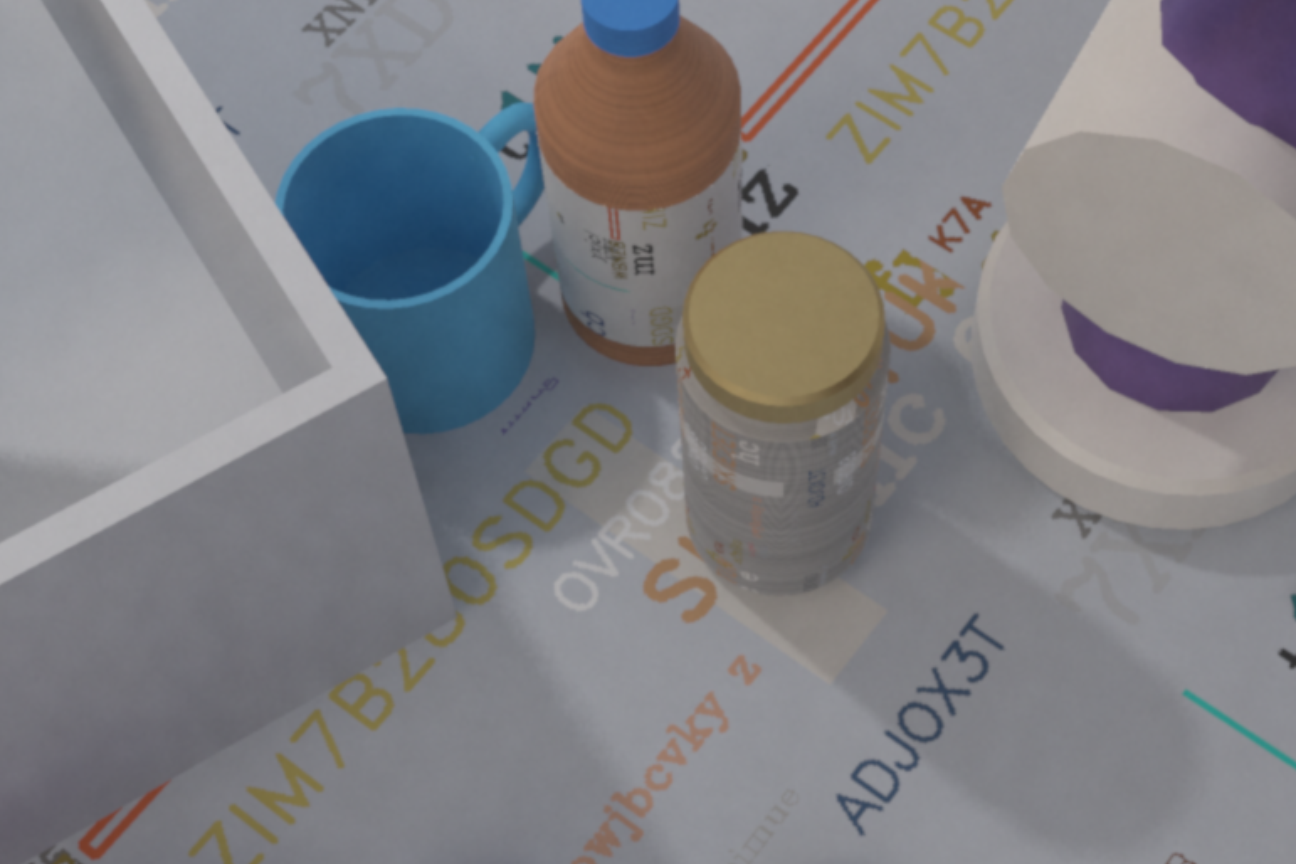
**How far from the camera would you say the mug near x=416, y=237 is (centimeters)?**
About 83.5 centimeters

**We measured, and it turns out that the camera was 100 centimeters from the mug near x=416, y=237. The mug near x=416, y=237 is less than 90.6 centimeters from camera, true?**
Nope

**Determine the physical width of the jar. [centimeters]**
About 7.4 centimeters

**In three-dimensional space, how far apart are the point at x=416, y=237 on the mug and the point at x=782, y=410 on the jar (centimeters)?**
About 27.4 centimeters

